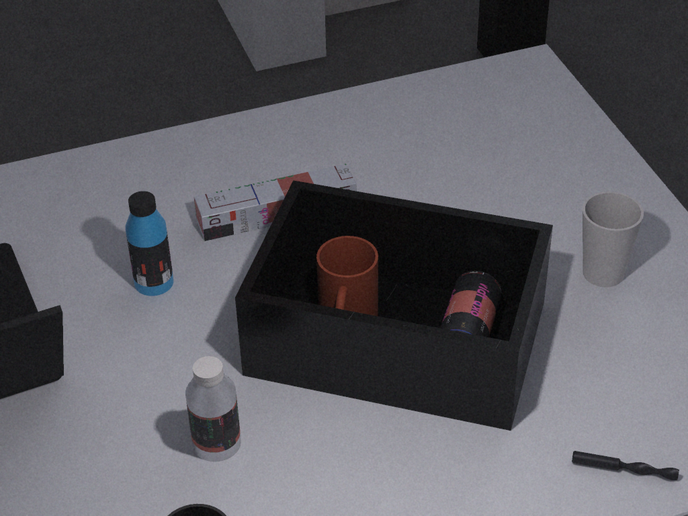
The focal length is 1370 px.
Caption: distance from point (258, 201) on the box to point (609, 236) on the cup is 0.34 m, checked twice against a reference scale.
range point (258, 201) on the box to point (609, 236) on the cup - 0.34 m.
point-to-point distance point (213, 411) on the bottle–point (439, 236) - 0.28 m.
